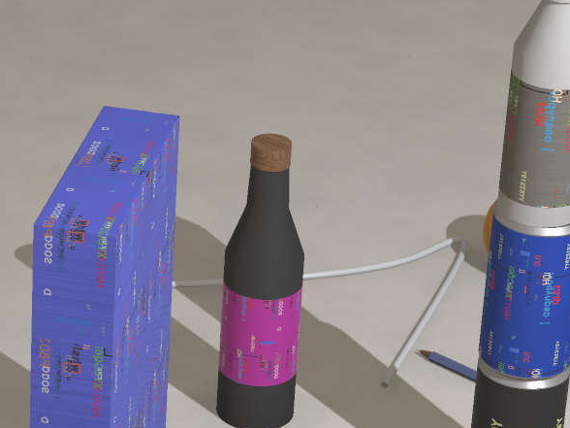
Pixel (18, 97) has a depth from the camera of 257 cm.
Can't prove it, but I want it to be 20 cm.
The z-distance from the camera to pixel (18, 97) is 257 cm.
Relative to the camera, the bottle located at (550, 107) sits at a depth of 182 cm.
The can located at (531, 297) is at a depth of 188 cm.
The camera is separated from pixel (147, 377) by 191 cm.
